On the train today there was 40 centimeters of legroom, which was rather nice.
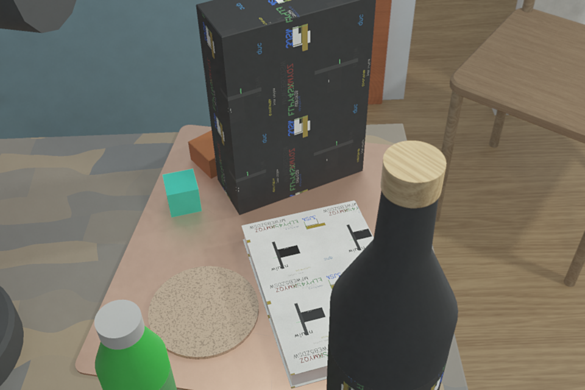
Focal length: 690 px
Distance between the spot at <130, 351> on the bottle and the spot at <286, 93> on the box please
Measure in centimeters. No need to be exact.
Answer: 29 centimeters
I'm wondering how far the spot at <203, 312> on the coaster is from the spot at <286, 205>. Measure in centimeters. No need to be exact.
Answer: 16 centimeters
